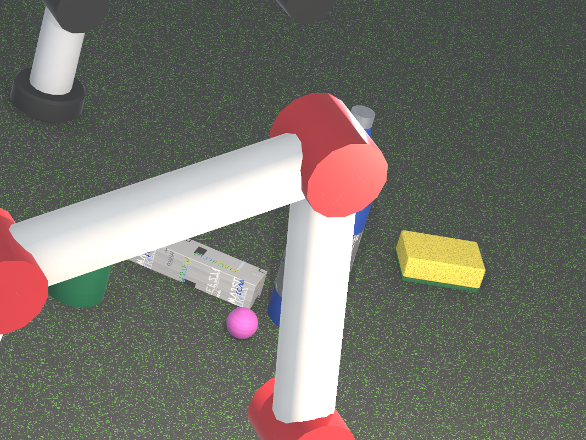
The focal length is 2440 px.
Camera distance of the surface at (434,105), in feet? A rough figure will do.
Around 12 ft.
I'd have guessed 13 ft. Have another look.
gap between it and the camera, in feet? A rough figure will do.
Around 12 ft.
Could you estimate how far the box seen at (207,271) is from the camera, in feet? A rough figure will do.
Around 10 ft.
